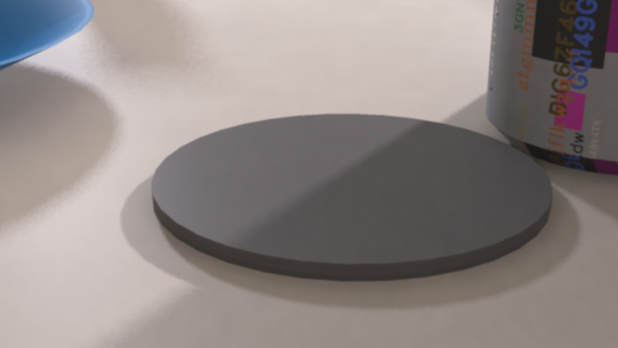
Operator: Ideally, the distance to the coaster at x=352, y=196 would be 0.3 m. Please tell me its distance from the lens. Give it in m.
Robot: 0.222 m
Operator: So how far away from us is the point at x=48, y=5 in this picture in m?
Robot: 0.355 m
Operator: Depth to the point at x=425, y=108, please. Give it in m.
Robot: 0.3 m
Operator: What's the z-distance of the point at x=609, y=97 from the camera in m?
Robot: 0.234 m
